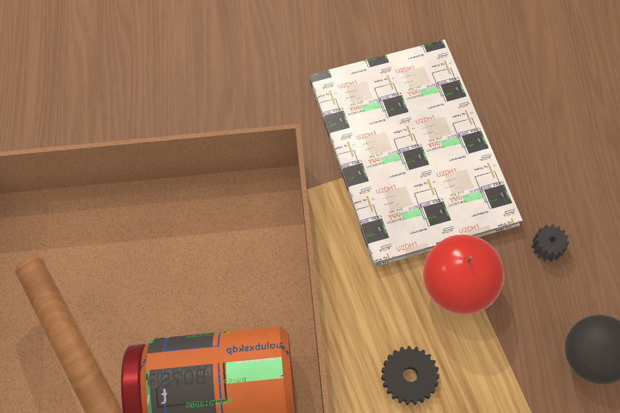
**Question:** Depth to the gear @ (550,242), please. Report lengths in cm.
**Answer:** 76.6cm.

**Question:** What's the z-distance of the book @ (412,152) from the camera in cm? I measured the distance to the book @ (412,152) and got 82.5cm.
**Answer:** 82.5cm.

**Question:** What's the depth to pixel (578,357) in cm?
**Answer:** 71.2cm.

